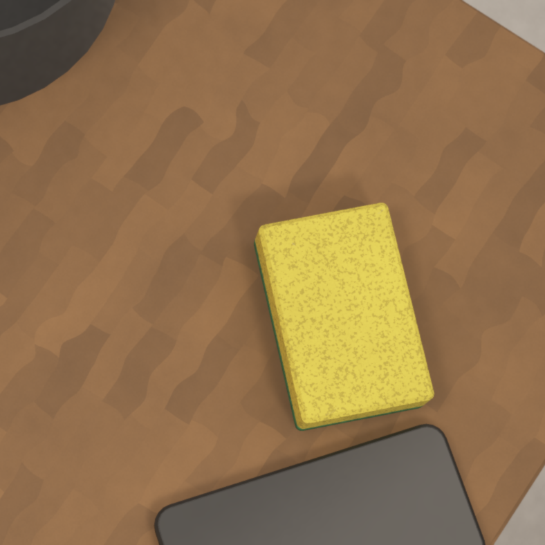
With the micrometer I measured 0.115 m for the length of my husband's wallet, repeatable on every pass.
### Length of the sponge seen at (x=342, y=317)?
approximately 0.098 m

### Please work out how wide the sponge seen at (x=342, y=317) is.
approximately 0.065 m

